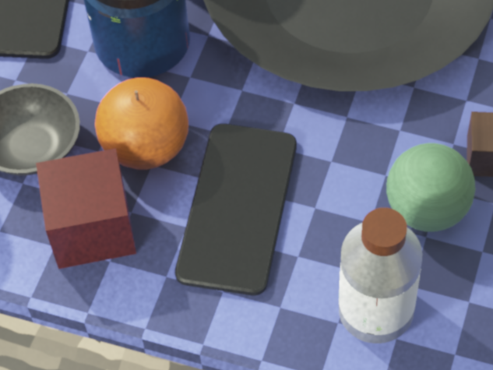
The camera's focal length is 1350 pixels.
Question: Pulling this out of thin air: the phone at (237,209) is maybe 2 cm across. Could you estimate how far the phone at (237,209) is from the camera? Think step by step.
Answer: Real size ≈ 6.9 cm
Edge pixels: (193, 199), (281, 218)
Size in pixels = sqrt((281 - 193)^2 + (218 - 199)^2) = 90 px
Distance = focal length * real size / size in pixels = 1350 * 6.9 / 90 = 103.5 cm
